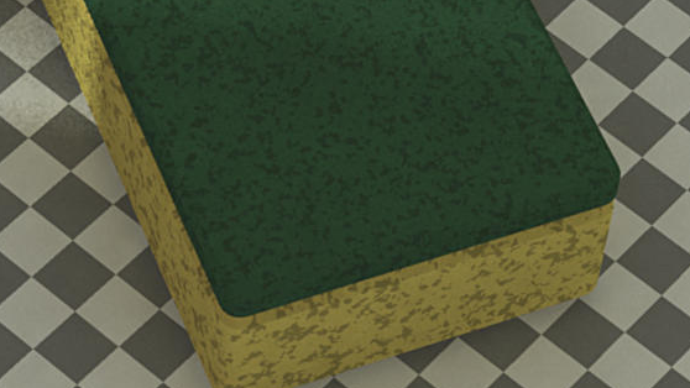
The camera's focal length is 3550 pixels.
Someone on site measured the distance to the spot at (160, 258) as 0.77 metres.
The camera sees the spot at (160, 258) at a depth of 0.77 metres.
